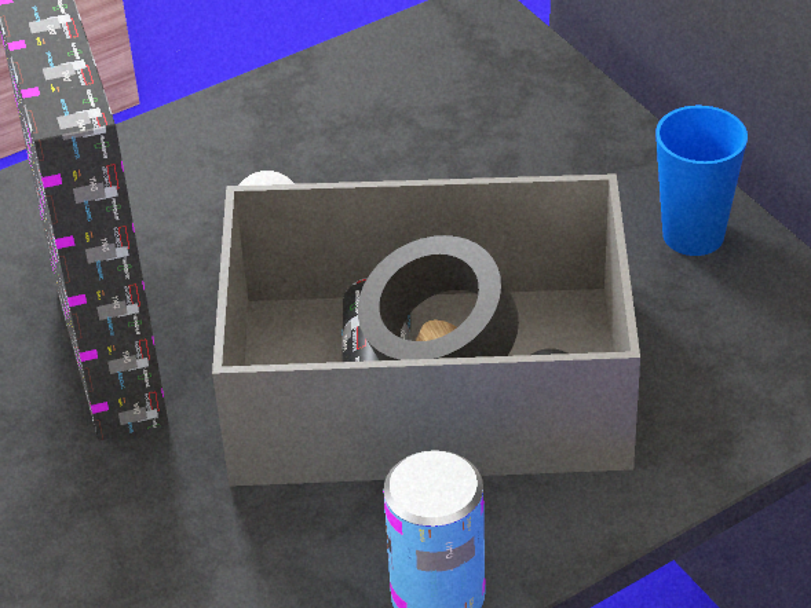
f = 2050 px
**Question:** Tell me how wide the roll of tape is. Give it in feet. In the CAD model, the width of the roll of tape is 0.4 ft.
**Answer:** 0.4 ft.

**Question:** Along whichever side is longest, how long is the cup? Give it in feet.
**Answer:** Approx. 0.4 ft.

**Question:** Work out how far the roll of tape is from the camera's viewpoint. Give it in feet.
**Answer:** Approx. 5.5 ft.

